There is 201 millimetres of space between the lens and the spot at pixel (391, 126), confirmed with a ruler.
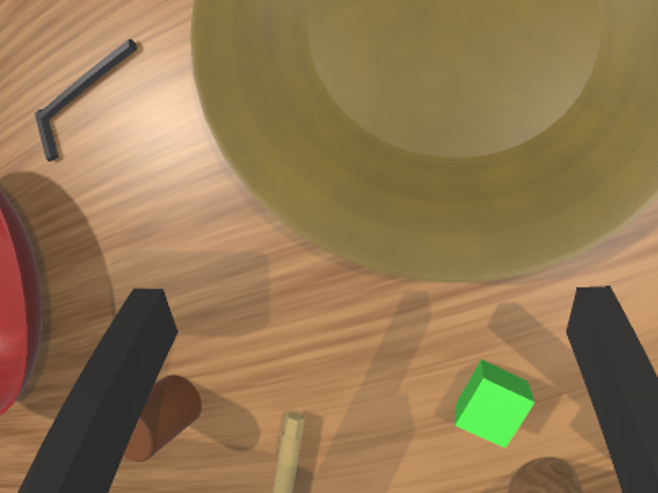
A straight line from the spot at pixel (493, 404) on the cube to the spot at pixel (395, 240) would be 76 millimetres long.
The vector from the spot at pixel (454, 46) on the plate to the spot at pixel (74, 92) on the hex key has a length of 202 millimetres.
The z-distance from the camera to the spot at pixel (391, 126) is 201 millimetres.
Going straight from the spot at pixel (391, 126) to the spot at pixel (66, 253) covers 195 millimetres.
